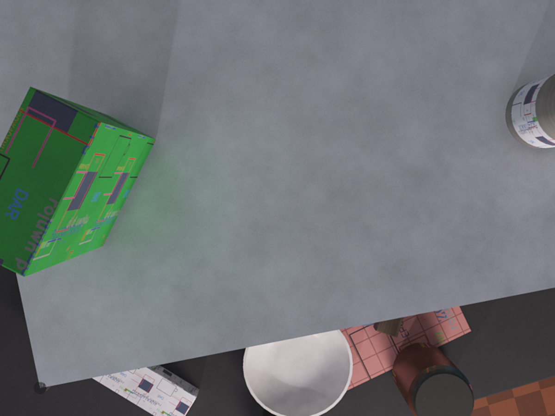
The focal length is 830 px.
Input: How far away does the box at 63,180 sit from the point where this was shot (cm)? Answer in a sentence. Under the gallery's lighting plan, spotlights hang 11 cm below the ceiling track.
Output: The distance between the lens and the box at 63,180 is 39.7 cm.
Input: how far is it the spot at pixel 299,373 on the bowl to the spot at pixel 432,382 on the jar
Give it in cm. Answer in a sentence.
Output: Between the spot at pixel 299,373 on the bowl and the spot at pixel 432,382 on the jar, the distance is 19.7 cm.
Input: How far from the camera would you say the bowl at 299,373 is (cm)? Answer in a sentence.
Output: The z-distance from the camera to the bowl at 299,373 is 101.2 cm.
